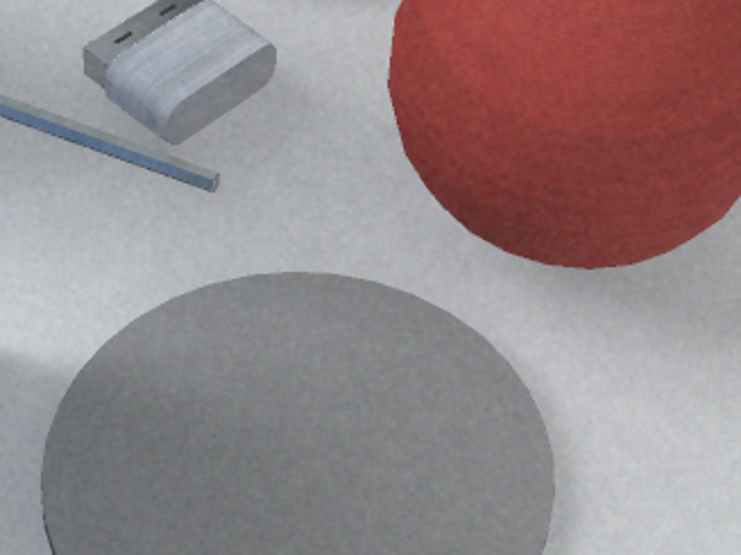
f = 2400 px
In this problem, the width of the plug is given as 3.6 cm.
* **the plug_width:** 3.6 cm
